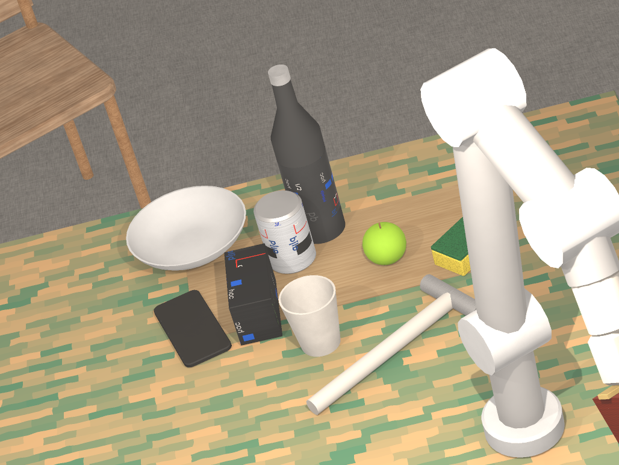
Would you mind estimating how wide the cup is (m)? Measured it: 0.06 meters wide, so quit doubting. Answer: That's given as 0.06 meters.
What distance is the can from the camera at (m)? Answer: That's 2.2 meters.
